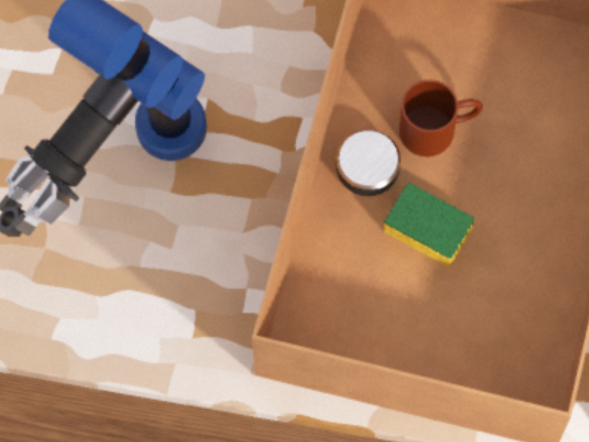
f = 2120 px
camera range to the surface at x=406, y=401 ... 8.8 ft
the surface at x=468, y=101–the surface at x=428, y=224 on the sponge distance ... 0.6 ft
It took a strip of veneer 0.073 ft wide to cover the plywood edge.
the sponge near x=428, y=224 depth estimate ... 9.1 ft
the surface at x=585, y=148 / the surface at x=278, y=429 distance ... 3 ft
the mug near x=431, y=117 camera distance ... 9.4 ft
